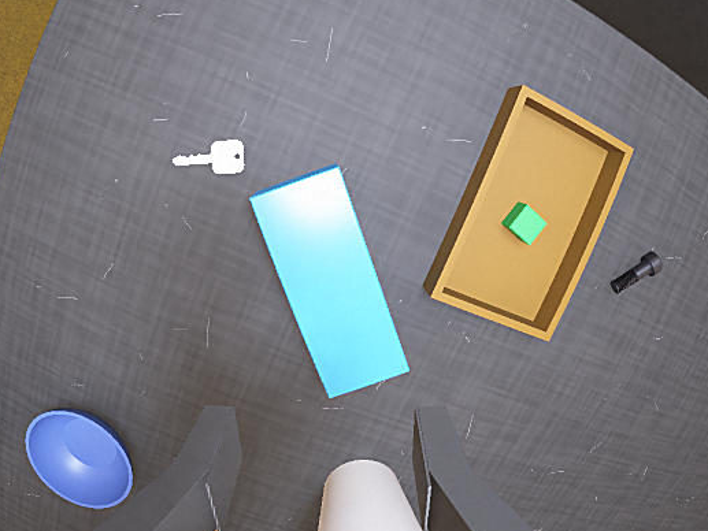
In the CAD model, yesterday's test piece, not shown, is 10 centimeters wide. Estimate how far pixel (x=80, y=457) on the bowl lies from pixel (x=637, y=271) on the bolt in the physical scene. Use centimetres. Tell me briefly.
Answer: Looks like 48 centimeters.
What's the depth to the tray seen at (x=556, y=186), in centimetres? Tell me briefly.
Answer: Around 35 centimeters.
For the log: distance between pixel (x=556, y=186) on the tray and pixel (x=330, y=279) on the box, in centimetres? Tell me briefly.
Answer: Straight line: 18 centimeters.
